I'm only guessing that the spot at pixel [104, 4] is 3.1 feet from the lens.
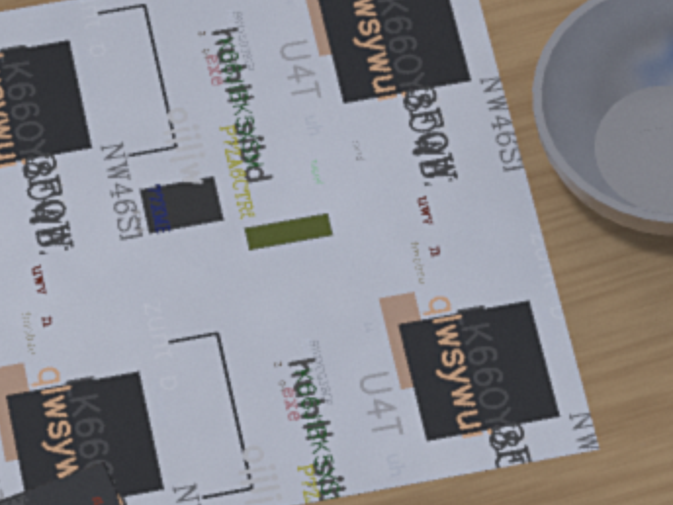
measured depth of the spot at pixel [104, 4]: 5 feet.
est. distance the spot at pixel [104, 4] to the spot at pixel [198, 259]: 0.4 feet.
